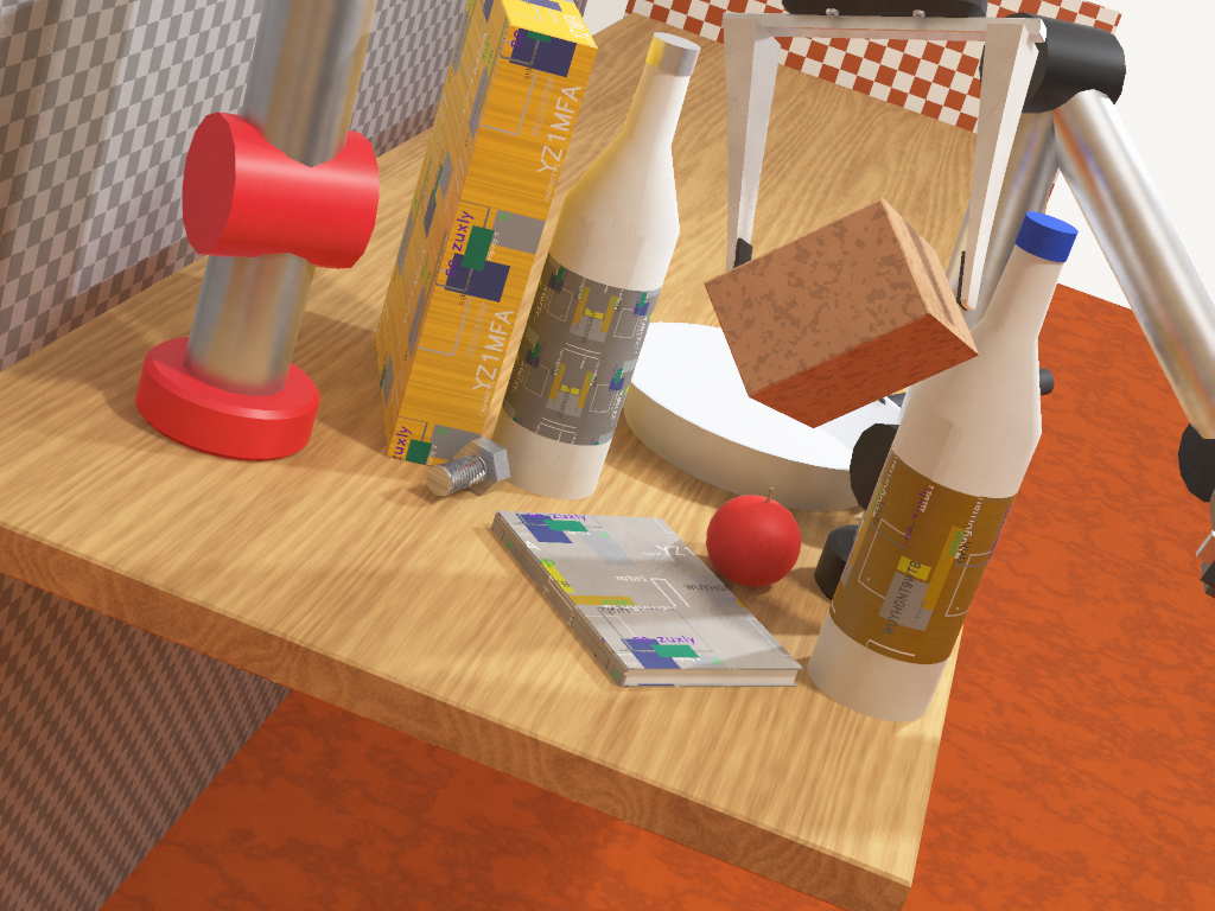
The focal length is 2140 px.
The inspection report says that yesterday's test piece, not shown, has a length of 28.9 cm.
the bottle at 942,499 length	30.5 cm
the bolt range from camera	134 cm
